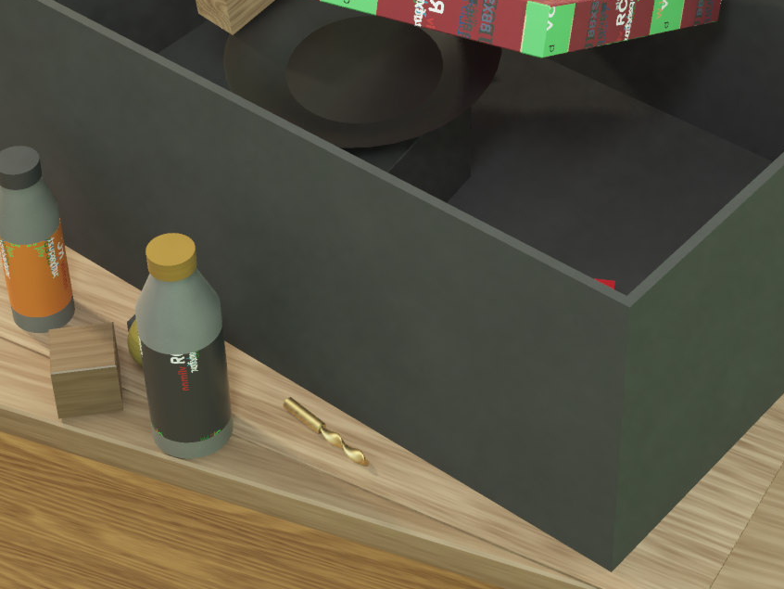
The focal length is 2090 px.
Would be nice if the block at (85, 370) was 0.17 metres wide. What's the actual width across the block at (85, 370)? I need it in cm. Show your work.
Distance ~ 135.7 cm
Edge pixels: (50, 374), (120, 366)
Size in the image = sqrt((120 - 50)**2 + (374 - 366)**2) = 70 px
Real size = distance * size in the image / focal length = 135.7 * 70 / 2090 = 4.5 cm
